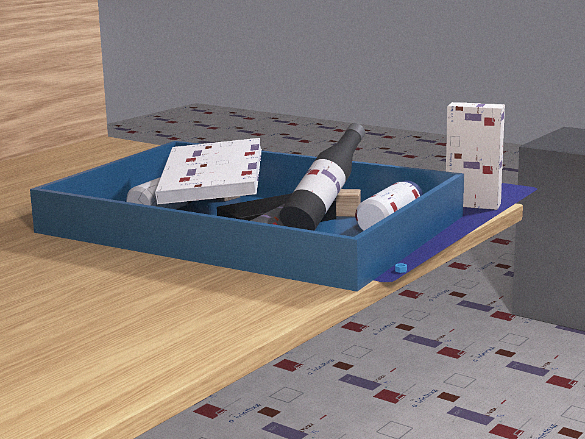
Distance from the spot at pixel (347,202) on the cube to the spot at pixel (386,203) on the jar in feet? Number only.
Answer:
0.4
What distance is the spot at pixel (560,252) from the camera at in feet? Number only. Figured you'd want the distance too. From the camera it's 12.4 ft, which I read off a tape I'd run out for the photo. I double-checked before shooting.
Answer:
12.4
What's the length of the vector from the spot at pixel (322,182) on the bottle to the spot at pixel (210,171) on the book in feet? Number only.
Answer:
0.8
